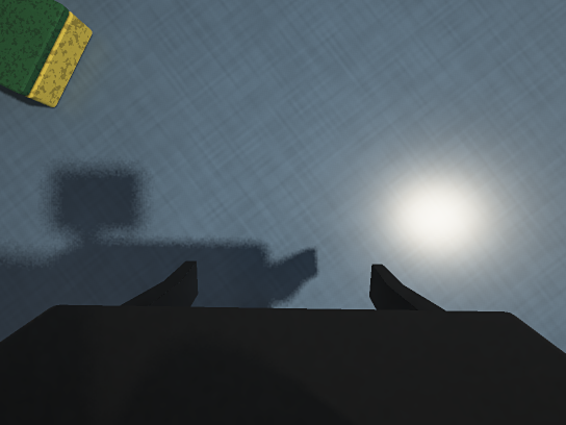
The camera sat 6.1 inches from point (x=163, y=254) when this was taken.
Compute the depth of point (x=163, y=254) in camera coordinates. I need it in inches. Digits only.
6.1
